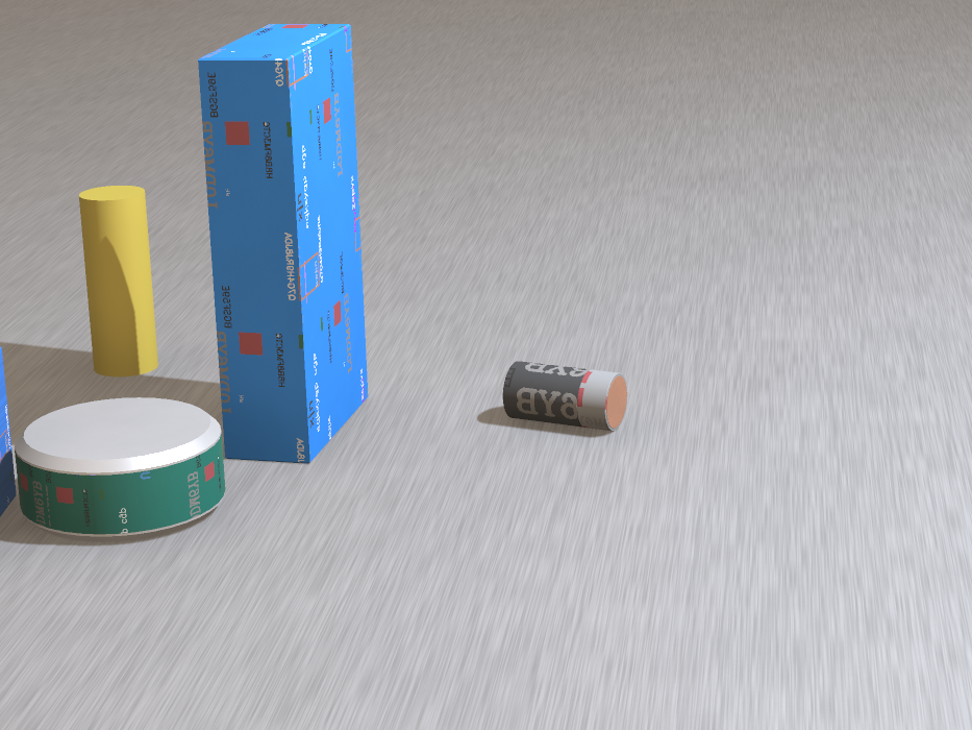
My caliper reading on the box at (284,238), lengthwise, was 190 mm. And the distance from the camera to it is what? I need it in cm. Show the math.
Actual span ≈ 19.0 cm (as stated)
Opposite edges: (273, 24), (294, 462)
Span in pixels = sqrt((294 - 273)^2 + (462 - 24)^2) = 439 px
Focal length ≈ 2150 px
Depth = focal length * actual span / span in pixels = 2150 * 19.0 / 439 = 93.1 cm
